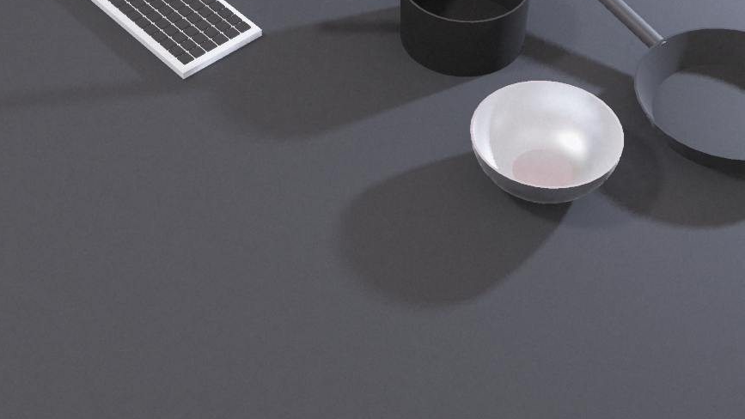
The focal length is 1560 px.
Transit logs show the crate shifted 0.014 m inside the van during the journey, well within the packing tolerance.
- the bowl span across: 0.18 m
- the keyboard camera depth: 2.11 m
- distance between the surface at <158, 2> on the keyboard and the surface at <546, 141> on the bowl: 0.56 m
